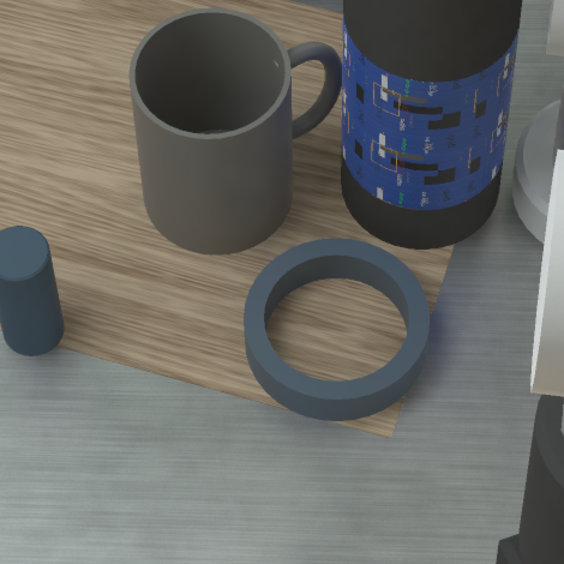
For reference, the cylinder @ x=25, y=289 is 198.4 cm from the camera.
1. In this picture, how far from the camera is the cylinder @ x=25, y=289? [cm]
198.4 cm
